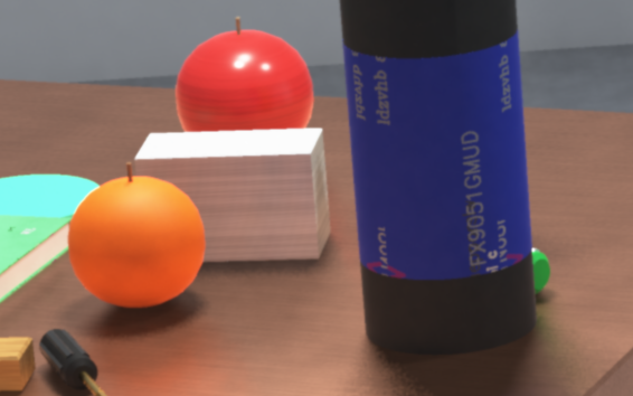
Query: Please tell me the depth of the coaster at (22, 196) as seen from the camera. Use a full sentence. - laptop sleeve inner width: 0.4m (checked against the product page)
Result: The coaster at (22, 196) has a depth from the camera of 2.4m.
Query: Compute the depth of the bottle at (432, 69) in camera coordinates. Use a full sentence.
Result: The bottle at (432, 69) sits 2m from the camera.
